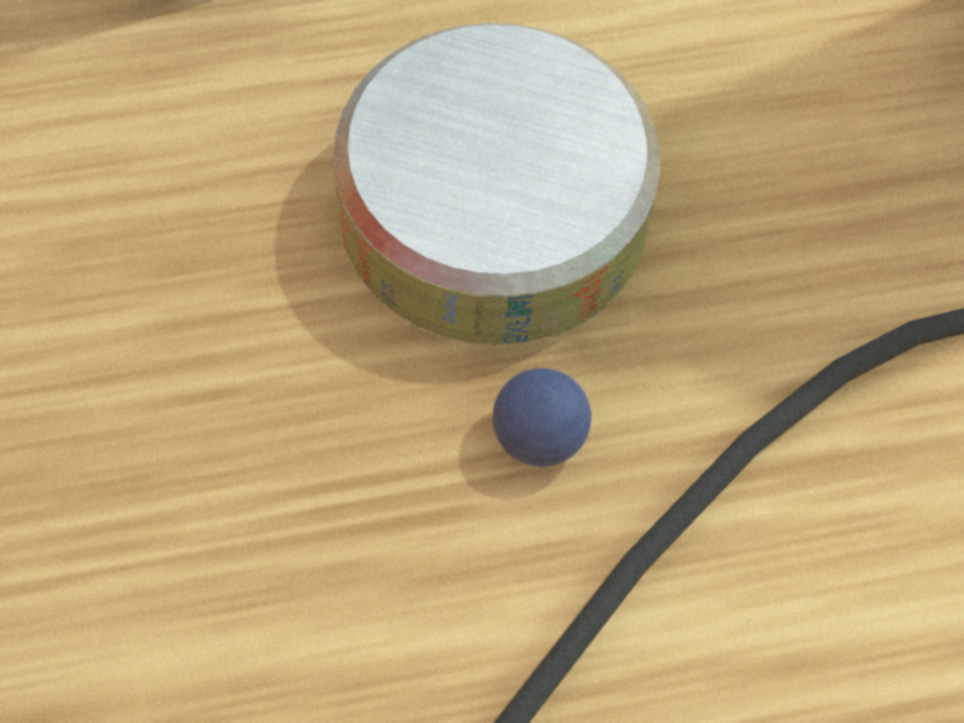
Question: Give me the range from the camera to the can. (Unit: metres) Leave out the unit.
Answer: 0.415

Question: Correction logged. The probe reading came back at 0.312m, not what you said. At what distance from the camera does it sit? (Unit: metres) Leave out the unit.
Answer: 0.312

